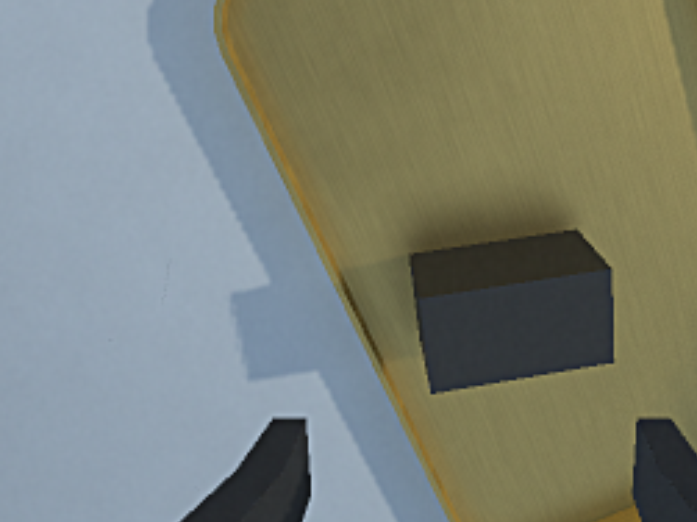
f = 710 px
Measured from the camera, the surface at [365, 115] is 11 inches away.
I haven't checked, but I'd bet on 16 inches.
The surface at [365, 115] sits 11 inches from the camera.
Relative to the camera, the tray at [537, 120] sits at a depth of 11 inches.
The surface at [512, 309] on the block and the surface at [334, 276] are 2.9 inches apart.
